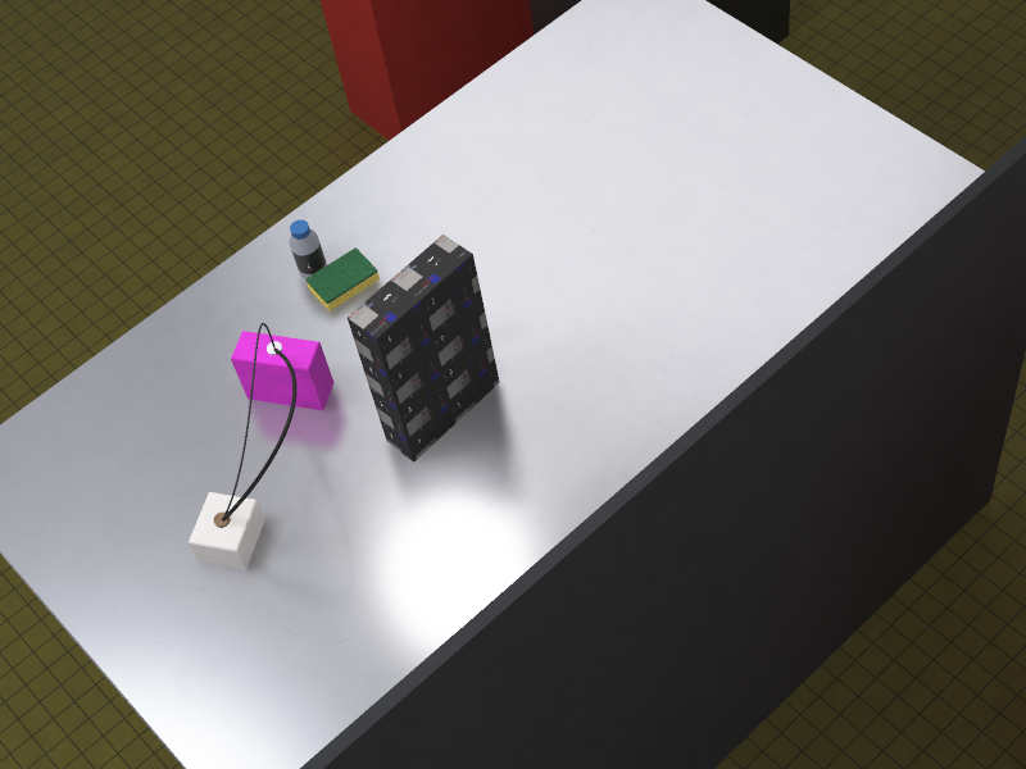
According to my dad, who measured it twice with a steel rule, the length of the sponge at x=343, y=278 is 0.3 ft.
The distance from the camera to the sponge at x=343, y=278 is 7.6 ft.
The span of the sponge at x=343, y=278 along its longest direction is 0.3 ft.
